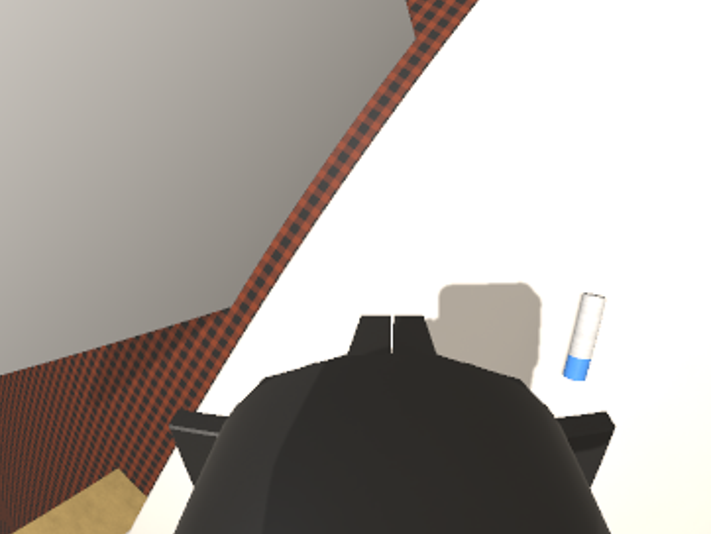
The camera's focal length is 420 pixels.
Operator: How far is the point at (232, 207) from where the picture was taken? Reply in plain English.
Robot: 87.8 cm, roughly.
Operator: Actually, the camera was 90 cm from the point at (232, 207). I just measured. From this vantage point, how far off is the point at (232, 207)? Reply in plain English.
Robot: Depth: 90 cm.
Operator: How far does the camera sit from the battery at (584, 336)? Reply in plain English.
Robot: 21.4 cm.
